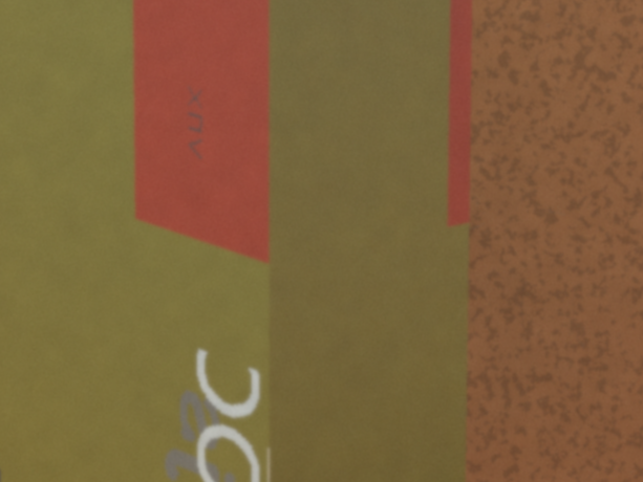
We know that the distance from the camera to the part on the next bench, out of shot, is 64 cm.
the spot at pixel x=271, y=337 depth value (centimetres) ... 50
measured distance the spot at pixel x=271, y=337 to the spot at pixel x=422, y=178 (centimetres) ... 3
